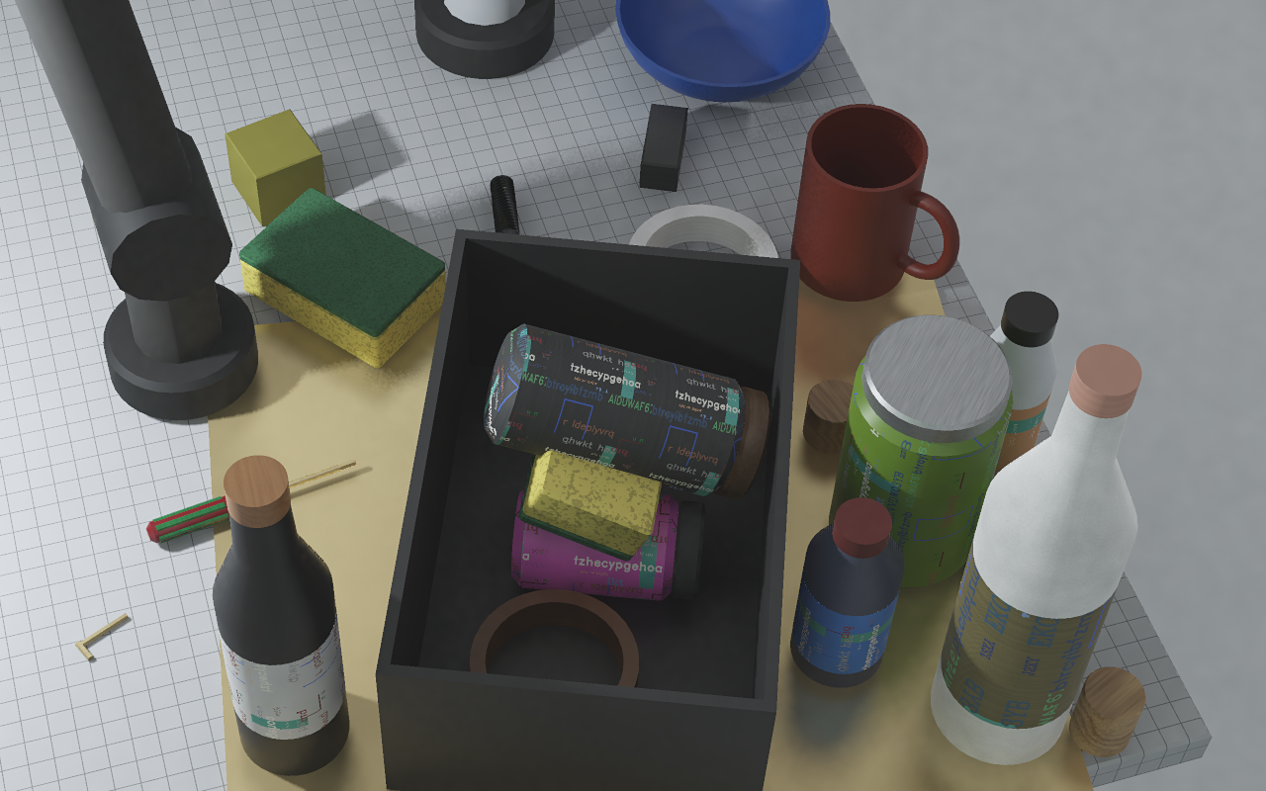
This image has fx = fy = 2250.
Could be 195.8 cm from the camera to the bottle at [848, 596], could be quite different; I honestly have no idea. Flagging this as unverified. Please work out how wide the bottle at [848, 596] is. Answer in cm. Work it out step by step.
Distance from the camera ≈ 120.8 cm
Edges: (800, 582), (896, 601)
Apparent span = √((896 - 800)² + (601 - 582)²) = 98 px
Actual span = distance from the camera × apparent span / focal length = 120.8 × 98 / 2250 = 5.3 cm
